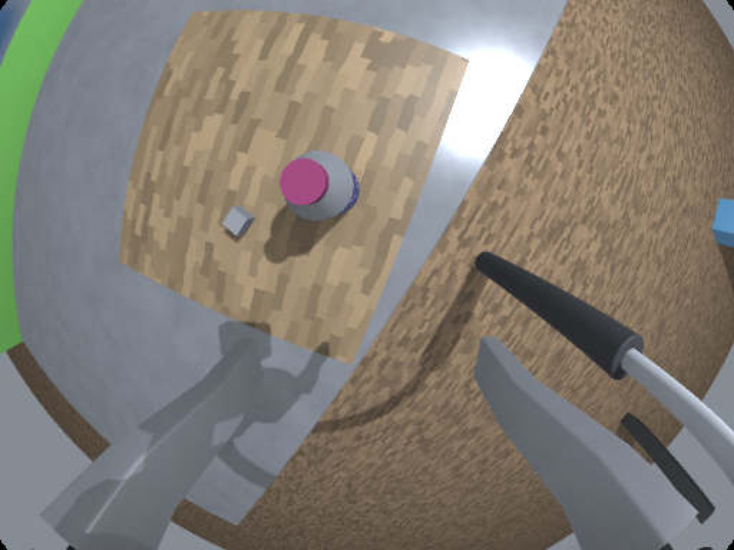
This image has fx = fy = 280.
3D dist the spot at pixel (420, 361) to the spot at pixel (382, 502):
124 cm.
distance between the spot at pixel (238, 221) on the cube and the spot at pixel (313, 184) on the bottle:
16 cm.
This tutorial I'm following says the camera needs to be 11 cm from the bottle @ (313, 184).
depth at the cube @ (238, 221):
29 cm.
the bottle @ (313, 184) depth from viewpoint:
17 cm.
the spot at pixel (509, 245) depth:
105 cm.
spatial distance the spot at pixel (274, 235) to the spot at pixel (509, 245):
101 cm.
